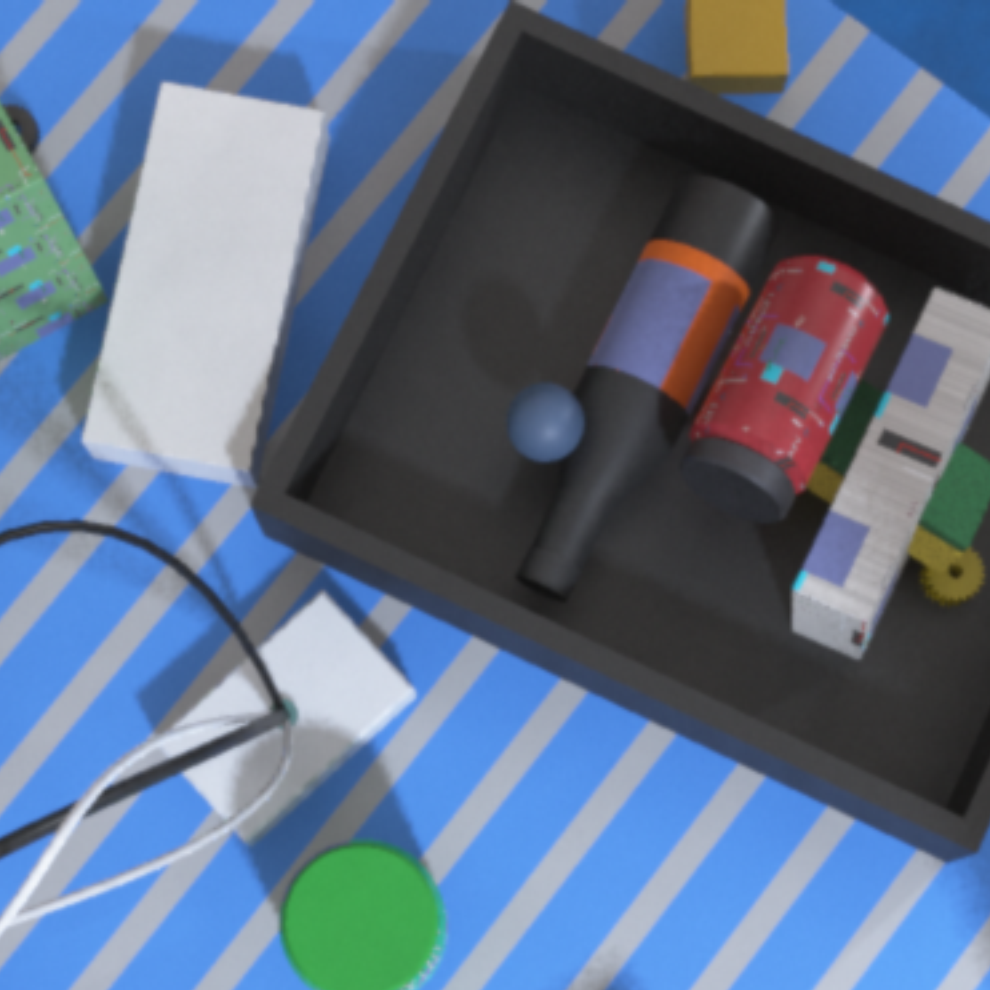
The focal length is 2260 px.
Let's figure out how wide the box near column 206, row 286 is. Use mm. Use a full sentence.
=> The span of the box near column 206, row 286 from edge to edge is 92 mm.
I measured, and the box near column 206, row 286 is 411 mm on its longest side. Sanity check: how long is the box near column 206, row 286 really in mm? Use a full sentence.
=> The span of the box near column 206, row 286 along its longest direction is 411 mm.
